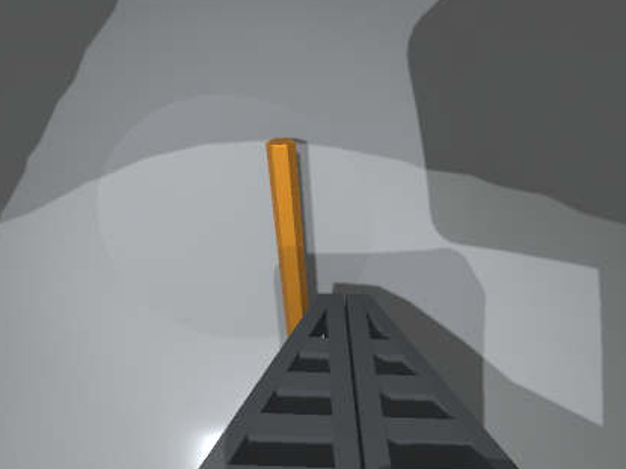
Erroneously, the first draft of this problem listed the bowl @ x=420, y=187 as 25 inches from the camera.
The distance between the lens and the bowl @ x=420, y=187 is 3.4 inches.
